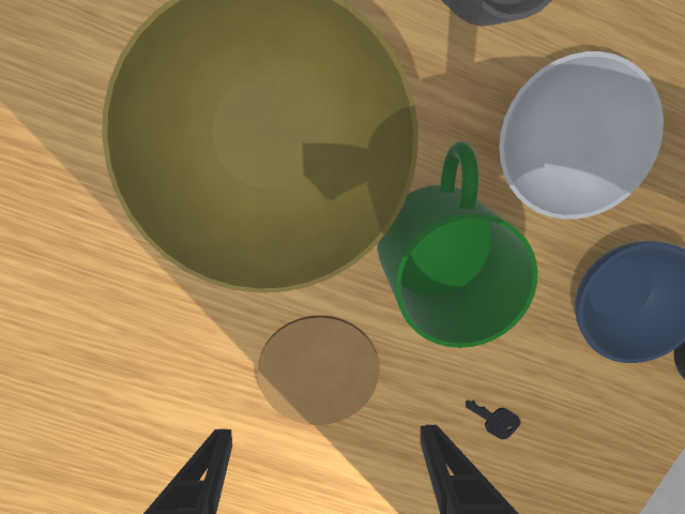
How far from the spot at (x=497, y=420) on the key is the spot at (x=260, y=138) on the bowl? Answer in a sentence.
As the crow flies, the spot at (x=260, y=138) on the bowl to the spot at (x=497, y=420) on the key is 11.8 inches.

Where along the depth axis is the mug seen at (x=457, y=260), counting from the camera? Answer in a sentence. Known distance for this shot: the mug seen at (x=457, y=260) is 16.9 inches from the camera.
The camera is separated from the mug seen at (x=457, y=260) by 16.9 inches.

